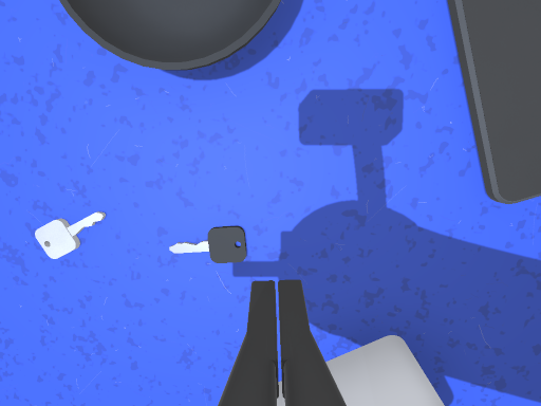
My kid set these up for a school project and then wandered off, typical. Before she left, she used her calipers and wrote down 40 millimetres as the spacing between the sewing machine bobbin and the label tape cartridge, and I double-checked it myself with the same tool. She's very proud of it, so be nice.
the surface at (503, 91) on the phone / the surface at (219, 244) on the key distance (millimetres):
171
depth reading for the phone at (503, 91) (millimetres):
131
